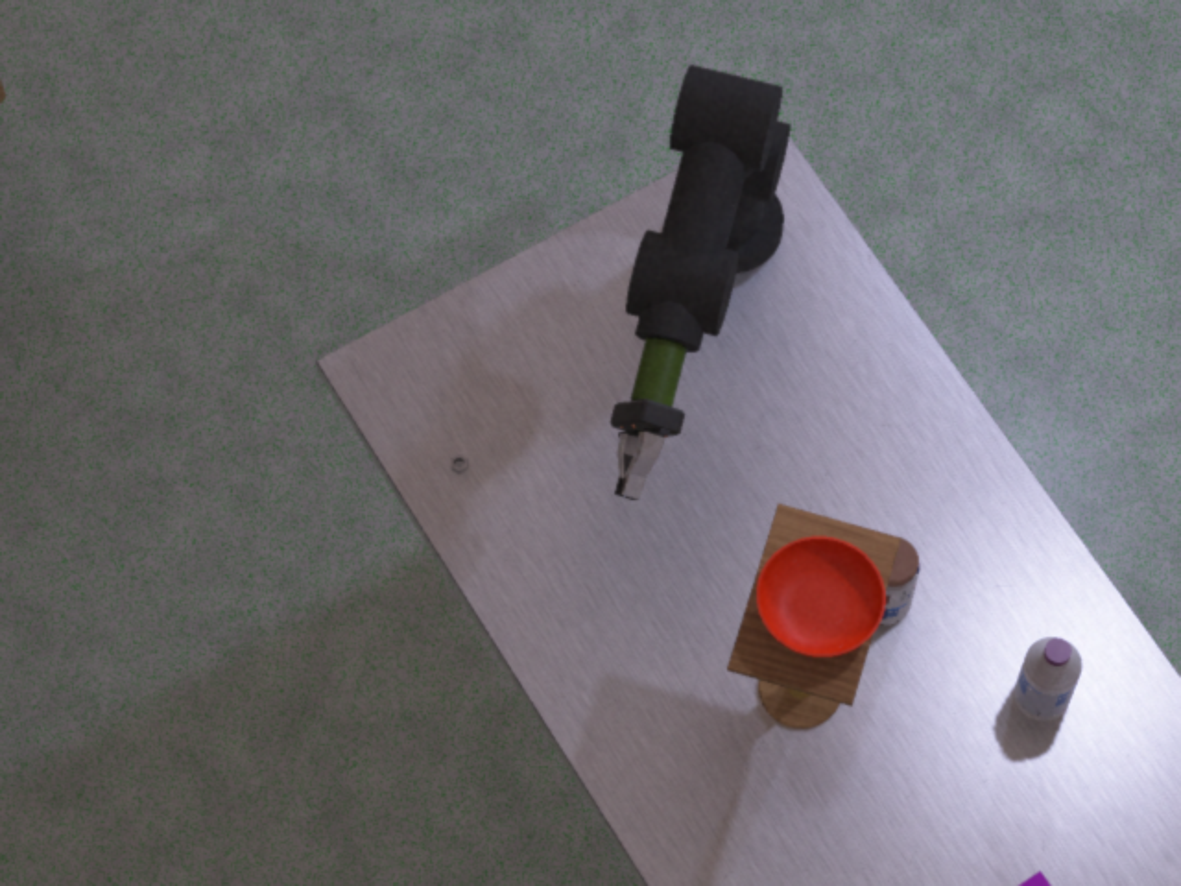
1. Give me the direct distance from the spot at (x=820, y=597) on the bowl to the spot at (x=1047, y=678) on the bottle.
~0.32 metres
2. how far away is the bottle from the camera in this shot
~3.64 metres
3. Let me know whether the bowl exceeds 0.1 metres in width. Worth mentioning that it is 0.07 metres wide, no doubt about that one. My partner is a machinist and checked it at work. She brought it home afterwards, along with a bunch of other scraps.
no
